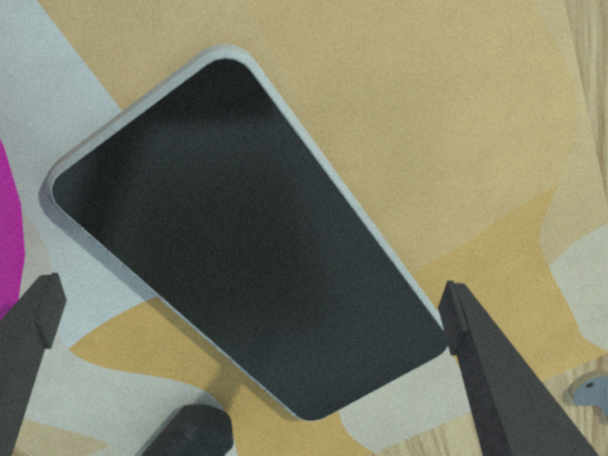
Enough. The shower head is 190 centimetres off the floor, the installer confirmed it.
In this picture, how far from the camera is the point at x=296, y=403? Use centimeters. 24.5
